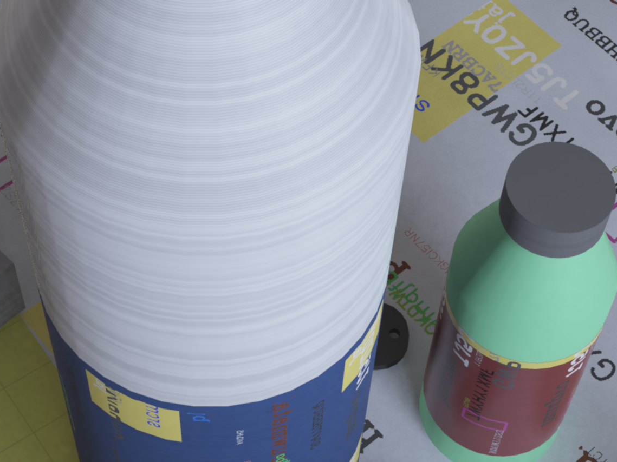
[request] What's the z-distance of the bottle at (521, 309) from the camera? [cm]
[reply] 42 centimeters
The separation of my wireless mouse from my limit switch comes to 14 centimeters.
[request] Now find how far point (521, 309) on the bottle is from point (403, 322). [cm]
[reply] 12 centimeters
